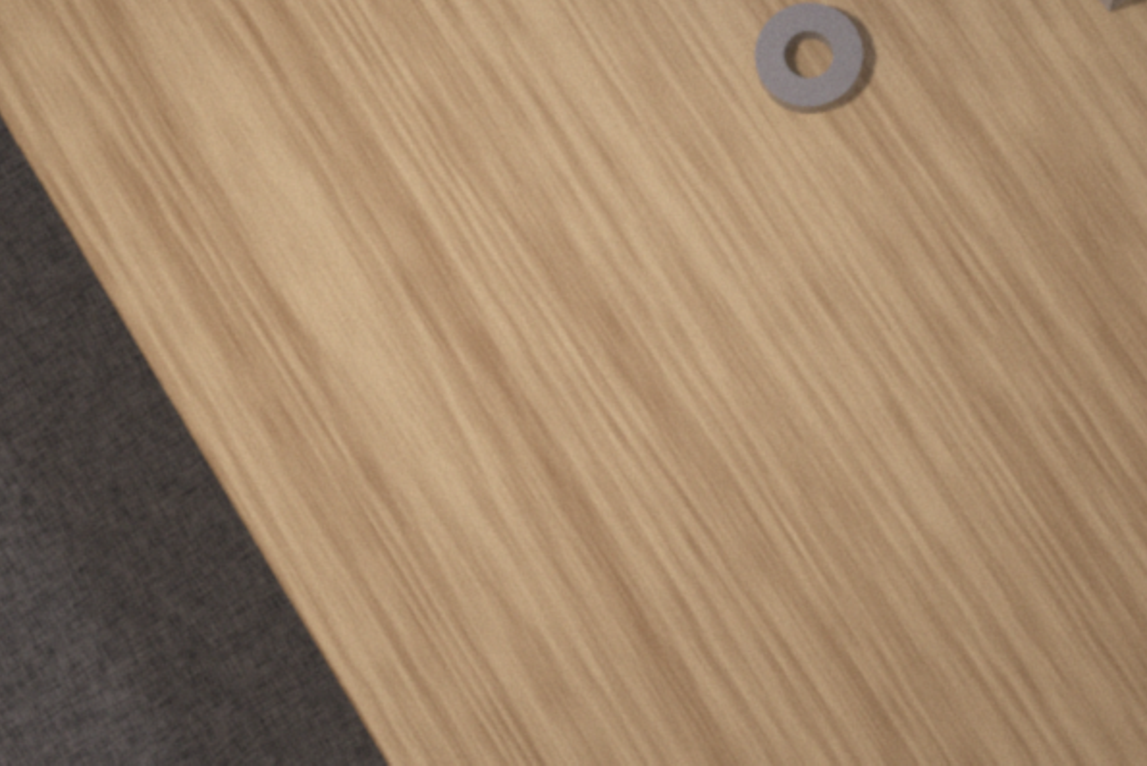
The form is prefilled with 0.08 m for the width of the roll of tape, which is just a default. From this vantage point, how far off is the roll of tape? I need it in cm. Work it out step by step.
Actual size ≈ 6.9 cm
Opposite edges: (756, 57), (862, 57)
Apparent size = 862 - 756 = 106 px
Focal length ≈ 3120 px
Depth = focal length * actual size / apparent size = 3120 * 6.9 / 106 = 203.1 cm
